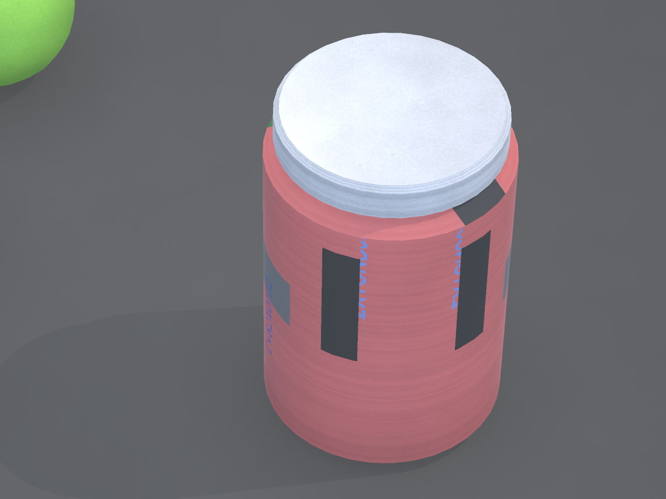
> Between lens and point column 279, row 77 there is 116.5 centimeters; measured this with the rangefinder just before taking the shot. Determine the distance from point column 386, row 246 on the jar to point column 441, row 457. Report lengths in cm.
around 12.1 centimeters
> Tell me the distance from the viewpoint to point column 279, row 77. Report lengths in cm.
116.5 centimeters
